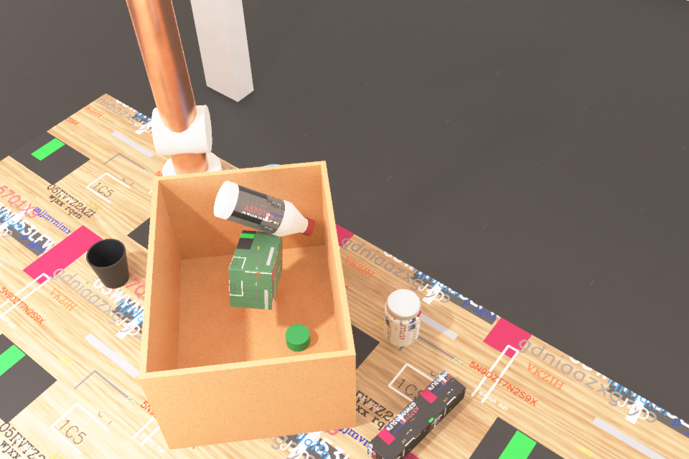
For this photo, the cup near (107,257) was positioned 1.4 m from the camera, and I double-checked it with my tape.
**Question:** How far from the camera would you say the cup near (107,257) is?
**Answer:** The camera sees the cup near (107,257) at a depth of 1.4 m.

